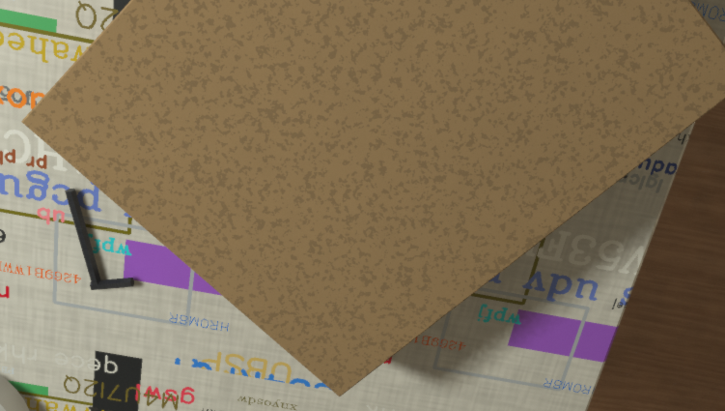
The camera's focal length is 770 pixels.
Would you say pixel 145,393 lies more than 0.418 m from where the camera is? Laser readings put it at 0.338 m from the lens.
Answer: No
